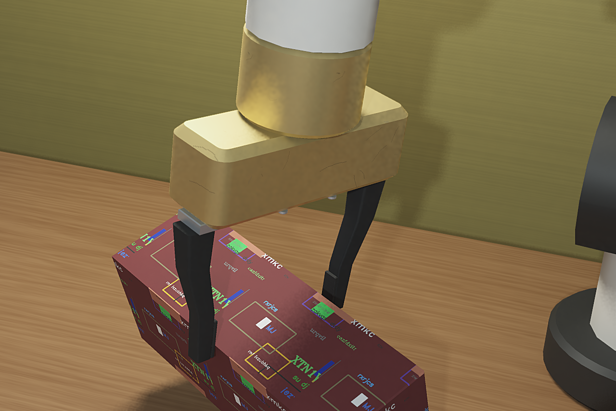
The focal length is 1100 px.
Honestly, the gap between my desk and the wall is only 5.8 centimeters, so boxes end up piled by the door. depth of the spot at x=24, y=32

119.1 centimeters

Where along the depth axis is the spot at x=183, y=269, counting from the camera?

55.9 centimeters

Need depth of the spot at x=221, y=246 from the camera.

65.5 centimeters

